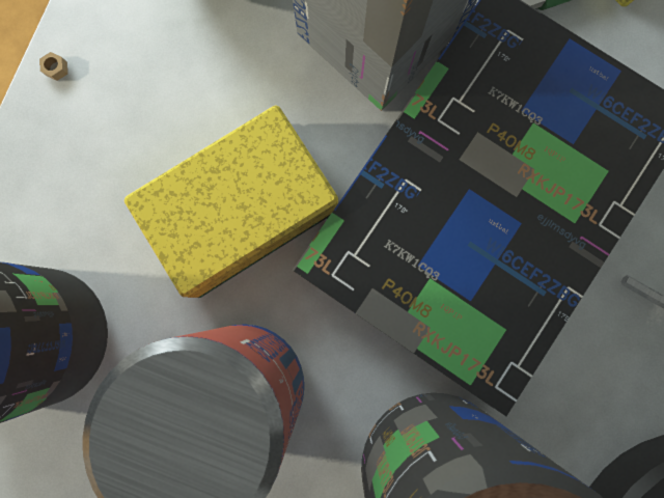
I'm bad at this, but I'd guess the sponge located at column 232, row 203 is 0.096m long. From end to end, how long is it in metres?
~0.093m
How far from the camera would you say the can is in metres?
~0.17m
